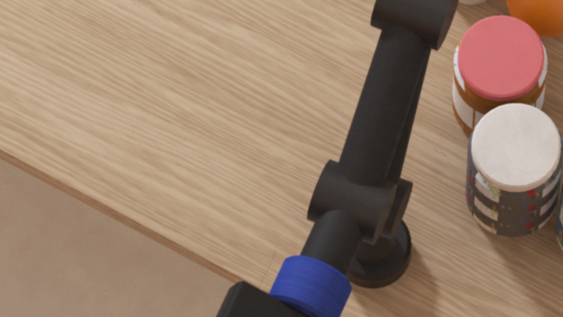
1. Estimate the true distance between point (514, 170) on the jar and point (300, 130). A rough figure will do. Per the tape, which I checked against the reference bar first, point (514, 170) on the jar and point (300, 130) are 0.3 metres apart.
0.3 metres
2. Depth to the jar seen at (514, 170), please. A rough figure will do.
3.4 metres
